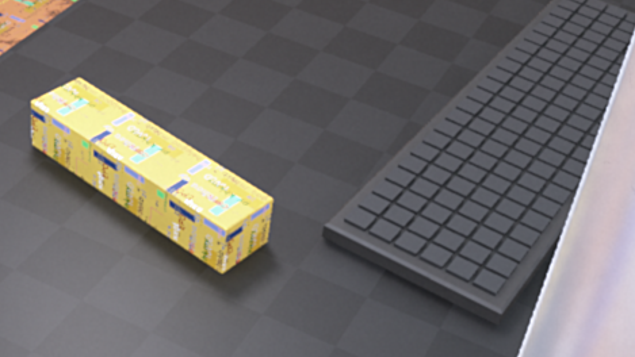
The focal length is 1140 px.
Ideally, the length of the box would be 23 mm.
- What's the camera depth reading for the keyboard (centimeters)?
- It's 82.1 centimetres away.
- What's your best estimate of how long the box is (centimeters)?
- close to 18.7 centimetres
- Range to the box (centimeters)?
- 73.2 centimetres, roughly.
